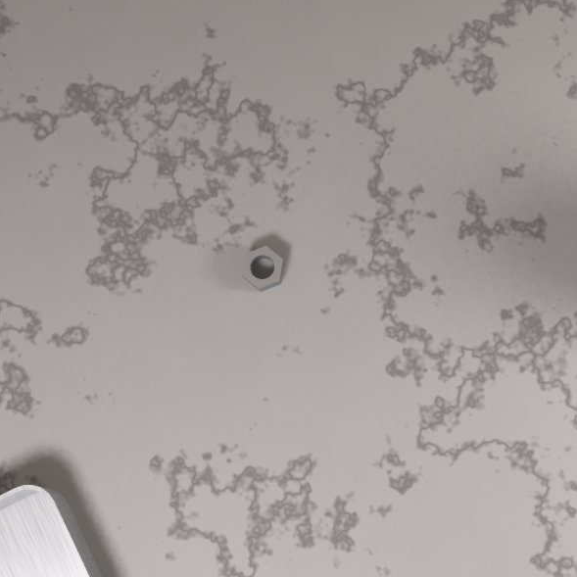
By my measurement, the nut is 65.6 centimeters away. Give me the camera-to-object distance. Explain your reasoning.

Depth = 65.6 cm (your figure)
So the depth is 65.6 cm.
